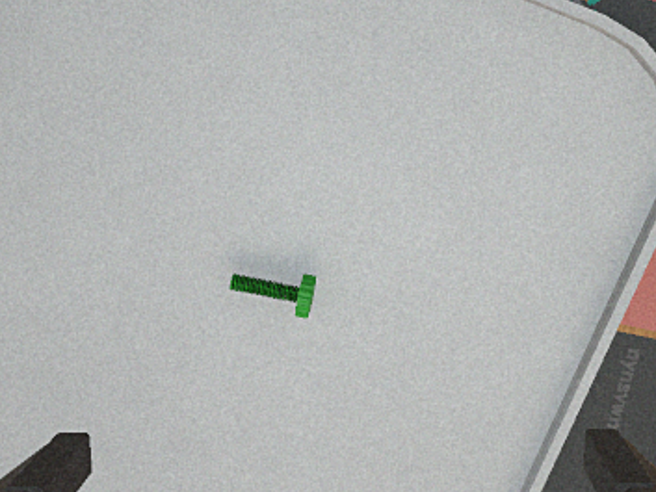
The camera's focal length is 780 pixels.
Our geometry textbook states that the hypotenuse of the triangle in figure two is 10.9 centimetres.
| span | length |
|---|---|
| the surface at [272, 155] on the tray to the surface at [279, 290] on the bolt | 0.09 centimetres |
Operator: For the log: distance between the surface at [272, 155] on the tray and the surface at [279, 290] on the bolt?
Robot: That 0.09 centimetres doesn't fit this picture. I'd estimate 4.5 centimetres.
